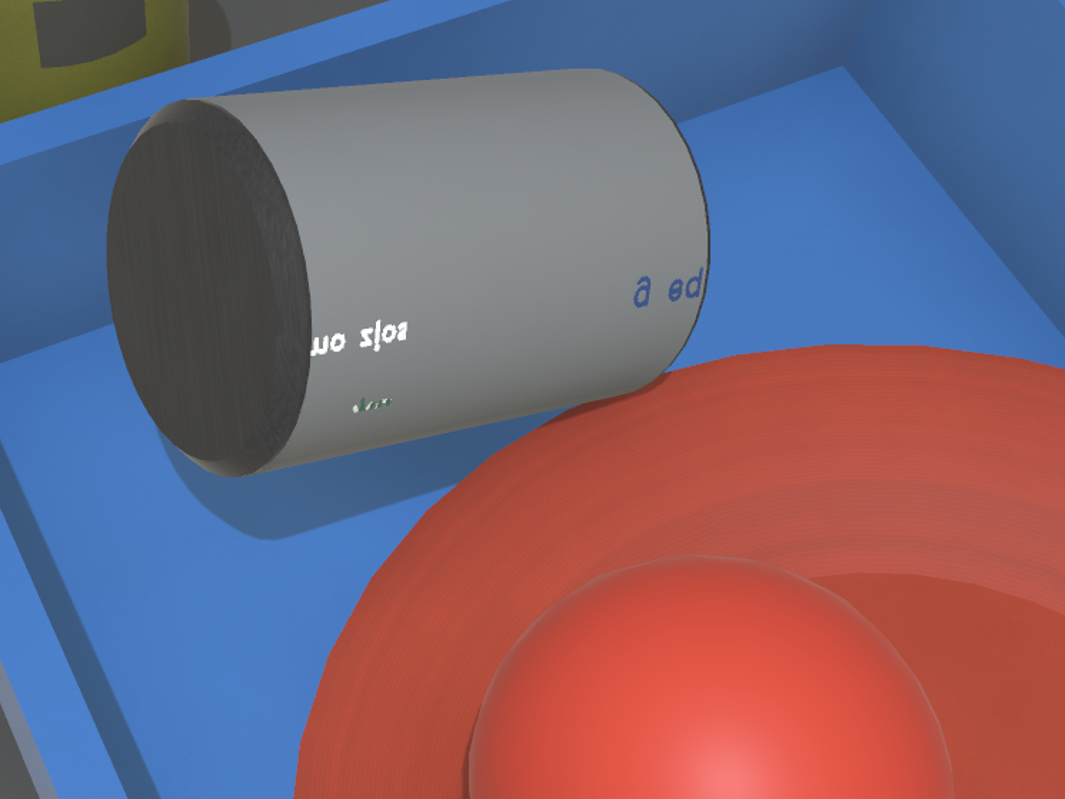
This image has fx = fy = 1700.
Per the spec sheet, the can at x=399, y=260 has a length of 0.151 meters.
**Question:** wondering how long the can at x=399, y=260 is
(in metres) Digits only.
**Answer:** 0.151

